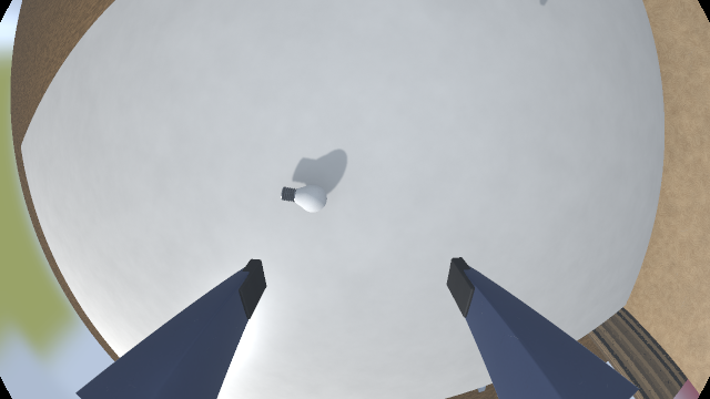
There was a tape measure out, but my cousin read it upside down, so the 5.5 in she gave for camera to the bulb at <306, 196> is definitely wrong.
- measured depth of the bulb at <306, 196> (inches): 8.8
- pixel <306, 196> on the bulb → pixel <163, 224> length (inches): 8.7
